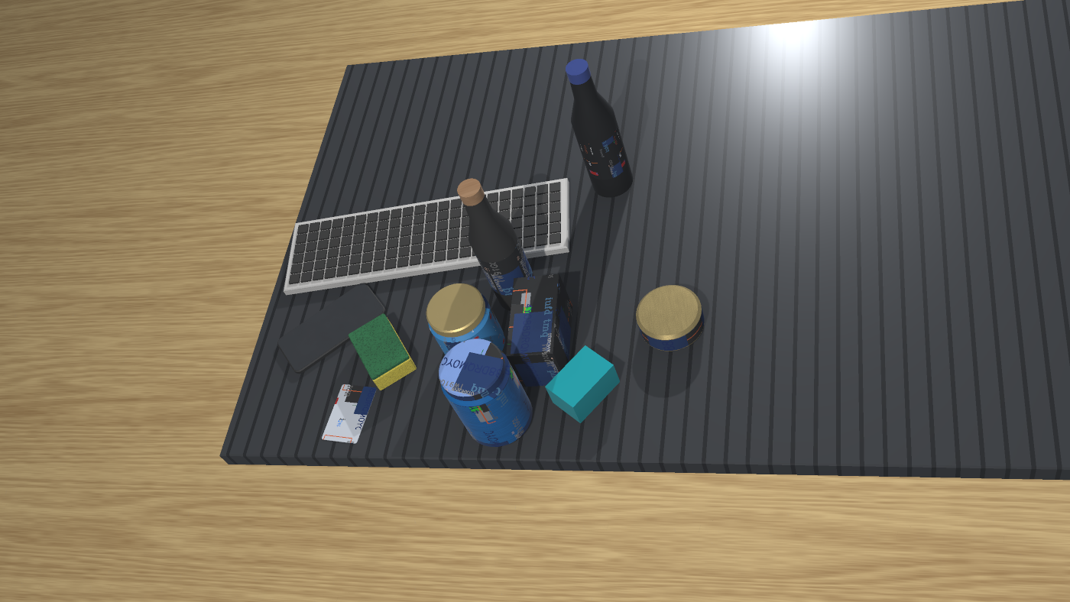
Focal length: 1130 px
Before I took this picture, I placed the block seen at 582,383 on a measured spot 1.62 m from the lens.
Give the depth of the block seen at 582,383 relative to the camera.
1.62 m

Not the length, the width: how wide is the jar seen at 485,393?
0.1 m

